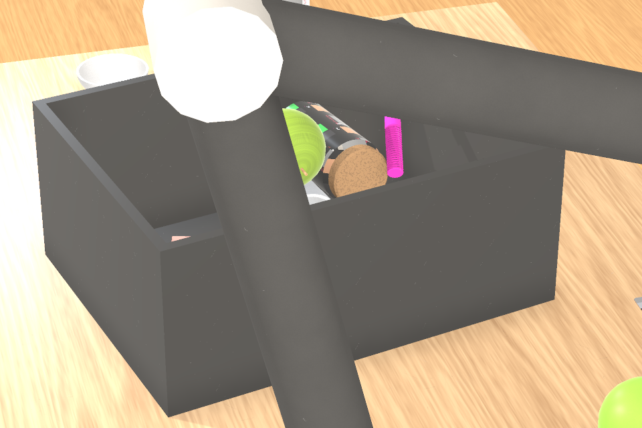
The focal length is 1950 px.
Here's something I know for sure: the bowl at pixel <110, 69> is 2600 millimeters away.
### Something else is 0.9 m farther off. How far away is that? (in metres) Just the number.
3.5

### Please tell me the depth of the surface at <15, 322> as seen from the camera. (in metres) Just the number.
2.112

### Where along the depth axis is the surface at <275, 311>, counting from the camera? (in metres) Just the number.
1.385

